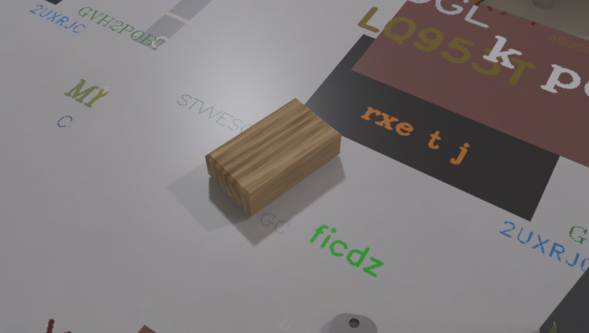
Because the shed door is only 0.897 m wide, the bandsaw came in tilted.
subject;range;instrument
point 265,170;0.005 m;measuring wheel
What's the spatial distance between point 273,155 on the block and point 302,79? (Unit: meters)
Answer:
0.067 m
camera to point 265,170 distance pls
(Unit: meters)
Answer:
That 0.005 m doesn't fit this picture. I'd estimate 0.258 m.
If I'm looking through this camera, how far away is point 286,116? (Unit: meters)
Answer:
0.277 m
